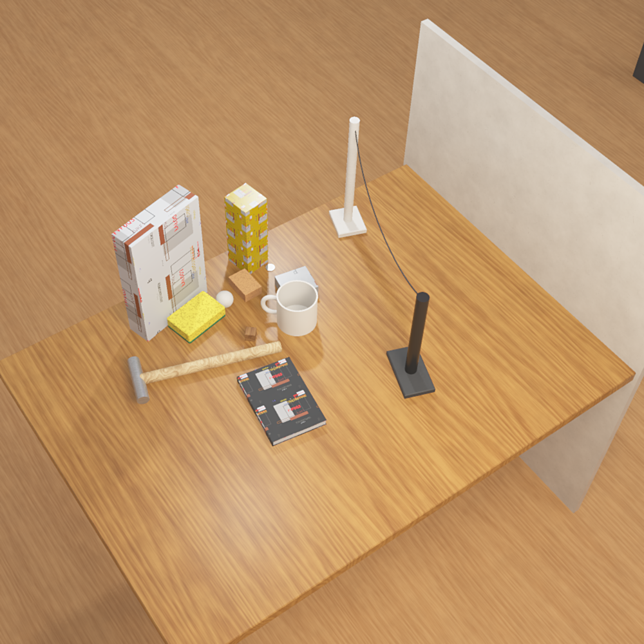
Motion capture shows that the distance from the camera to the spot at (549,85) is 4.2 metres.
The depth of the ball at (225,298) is 2.44 metres.
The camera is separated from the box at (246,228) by 2.41 metres.
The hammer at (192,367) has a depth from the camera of 2.33 metres.
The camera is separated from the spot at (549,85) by 4.2 metres.
